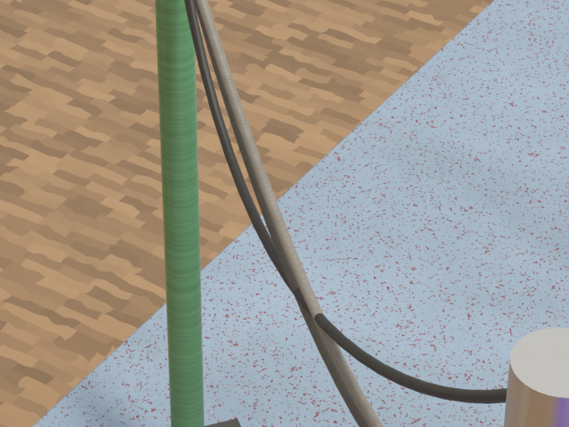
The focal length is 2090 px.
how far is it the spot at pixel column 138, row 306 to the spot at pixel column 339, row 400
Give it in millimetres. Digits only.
1517

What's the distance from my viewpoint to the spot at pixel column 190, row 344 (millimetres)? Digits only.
908

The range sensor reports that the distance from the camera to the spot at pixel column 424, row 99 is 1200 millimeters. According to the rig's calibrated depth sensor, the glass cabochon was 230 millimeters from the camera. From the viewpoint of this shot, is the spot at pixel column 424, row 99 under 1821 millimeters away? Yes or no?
Yes.

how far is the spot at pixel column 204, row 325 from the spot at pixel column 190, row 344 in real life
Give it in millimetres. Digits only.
161

